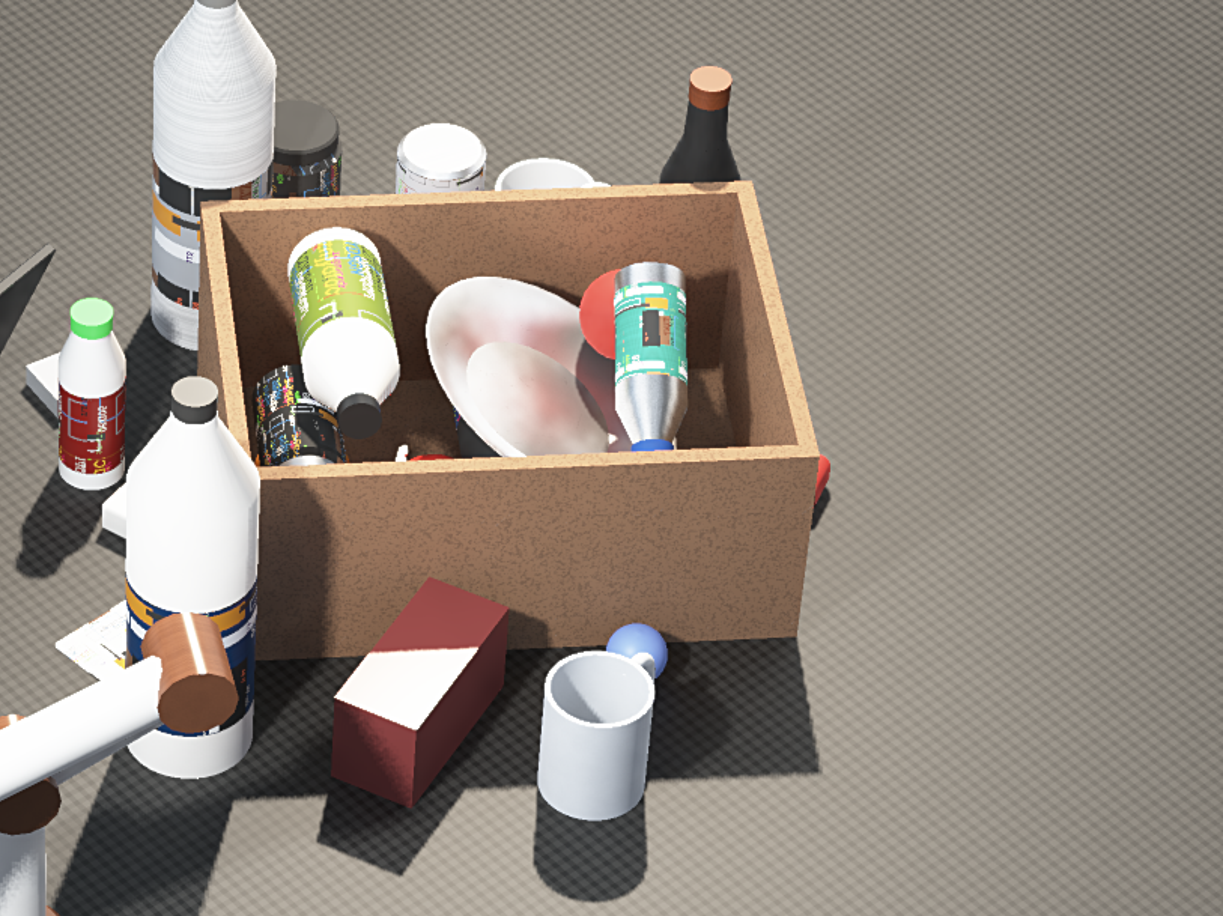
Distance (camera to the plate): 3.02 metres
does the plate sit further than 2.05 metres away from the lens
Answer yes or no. yes
